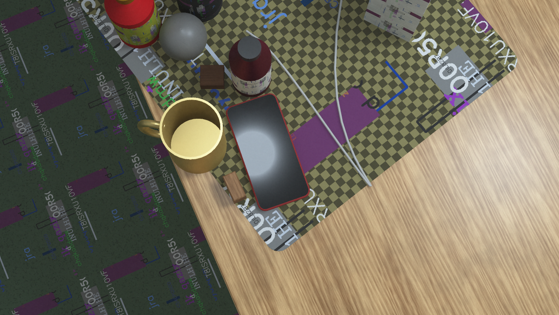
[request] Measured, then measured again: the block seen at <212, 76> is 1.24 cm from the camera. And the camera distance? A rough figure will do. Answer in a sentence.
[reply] It looks closer to 1.24 meters, so I'd double-check that 1.24 cm.
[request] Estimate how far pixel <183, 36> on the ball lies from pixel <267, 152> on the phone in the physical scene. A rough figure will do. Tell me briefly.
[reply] Somewhere around 0.2 meters.
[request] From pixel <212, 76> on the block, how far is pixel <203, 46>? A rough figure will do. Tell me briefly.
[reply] About 0.04 meters.
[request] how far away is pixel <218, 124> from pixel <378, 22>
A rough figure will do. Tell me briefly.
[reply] 0.27 meters or so.
